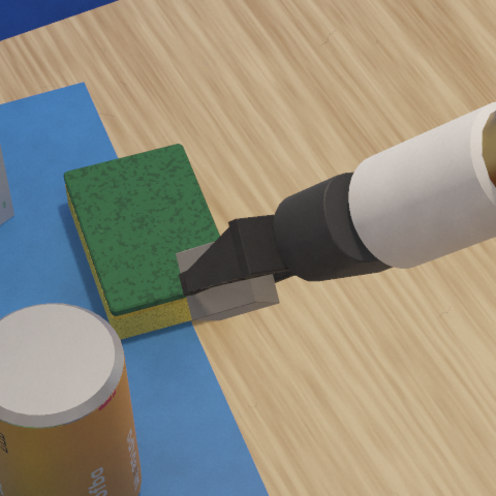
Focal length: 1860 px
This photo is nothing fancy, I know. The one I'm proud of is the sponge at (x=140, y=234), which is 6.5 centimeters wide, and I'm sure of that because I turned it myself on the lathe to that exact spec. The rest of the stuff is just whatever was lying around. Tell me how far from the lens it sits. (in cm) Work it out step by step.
Physical span ≈ 6.5 cm (from the question)
Endpoints: (88, 259), (211, 217)
Span in pixels = √((211 − 88)² + (259 − 217)²) = 130 px
Depth = focal length × physical span / span in pixels = 1860 × 6.5 / 130 = 93.0 cm
